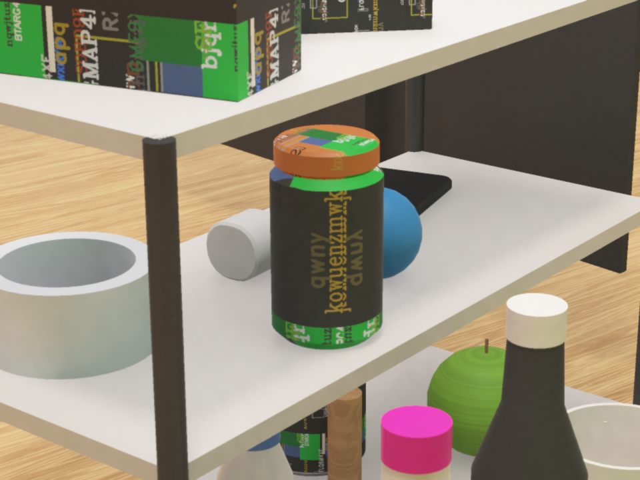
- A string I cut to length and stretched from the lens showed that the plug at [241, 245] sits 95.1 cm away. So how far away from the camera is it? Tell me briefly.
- Depth: 95.1 cm.
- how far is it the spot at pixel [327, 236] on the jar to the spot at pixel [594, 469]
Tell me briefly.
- Straight line: 23 cm.
